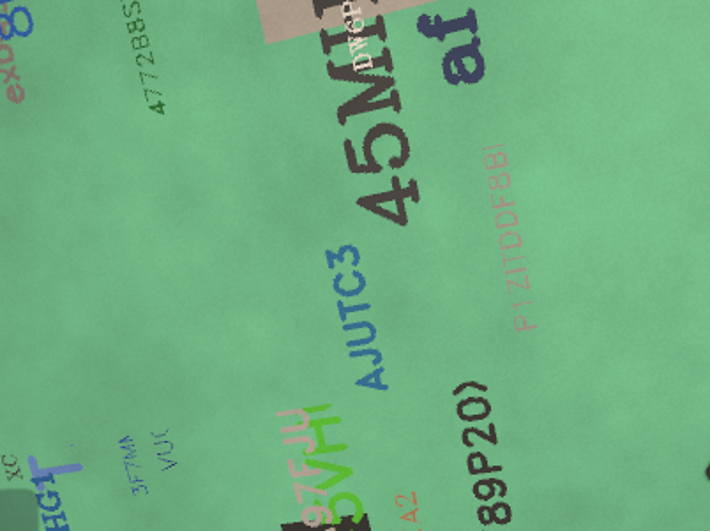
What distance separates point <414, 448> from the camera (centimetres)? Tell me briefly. Depth: 20 centimeters.
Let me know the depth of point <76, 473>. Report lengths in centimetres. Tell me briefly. Maybe 23 centimeters.
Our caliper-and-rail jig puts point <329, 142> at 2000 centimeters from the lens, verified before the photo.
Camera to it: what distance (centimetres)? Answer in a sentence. That 2000 centimeters doesn't fit this picture. I'd estimate 20 centimeters.
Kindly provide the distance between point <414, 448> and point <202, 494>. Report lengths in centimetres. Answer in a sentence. The distance is about 8 centimeters.
